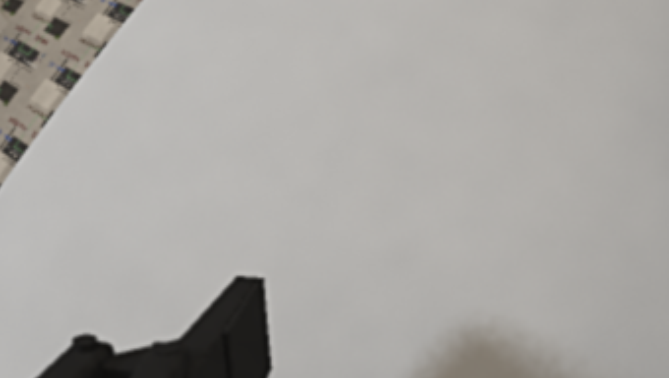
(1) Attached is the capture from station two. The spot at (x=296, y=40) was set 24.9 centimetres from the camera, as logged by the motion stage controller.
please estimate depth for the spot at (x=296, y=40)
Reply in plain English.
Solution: Depth: 24.9 centimetres.
